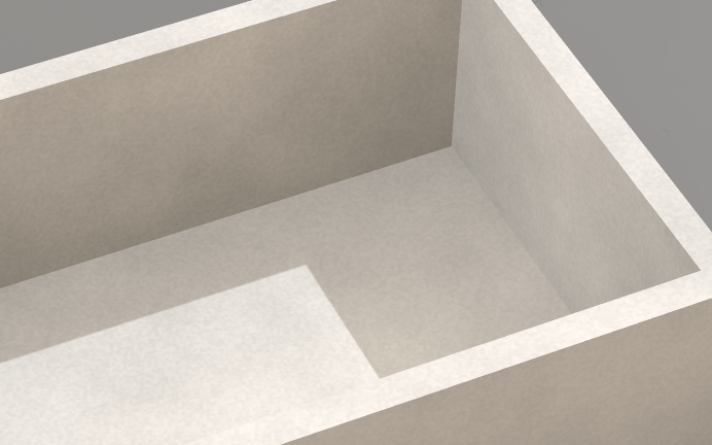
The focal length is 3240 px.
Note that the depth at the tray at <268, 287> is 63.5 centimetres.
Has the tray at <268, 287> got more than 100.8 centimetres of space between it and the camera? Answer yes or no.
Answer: No
